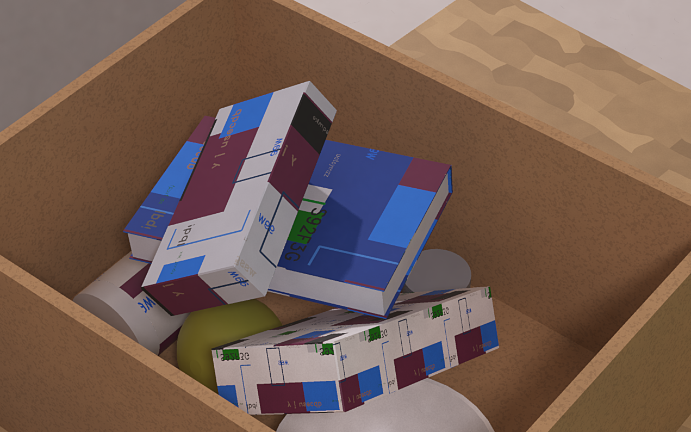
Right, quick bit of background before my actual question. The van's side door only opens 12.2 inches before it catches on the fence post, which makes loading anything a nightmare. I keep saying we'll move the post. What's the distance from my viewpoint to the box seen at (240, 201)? I'd say 39.3 inches.
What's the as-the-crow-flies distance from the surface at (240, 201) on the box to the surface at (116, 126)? roughly 6.9 inches
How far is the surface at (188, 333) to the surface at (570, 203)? Somewhere around 10.1 inches.
